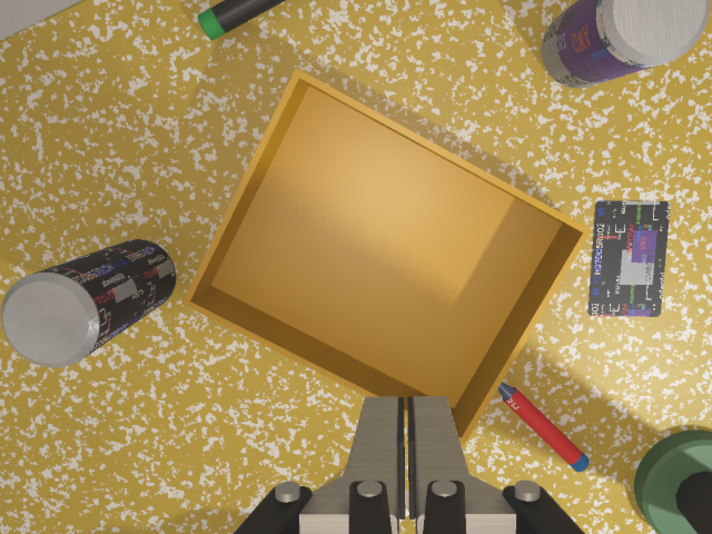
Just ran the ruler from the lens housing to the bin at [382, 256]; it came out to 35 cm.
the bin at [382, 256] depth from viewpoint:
35 cm
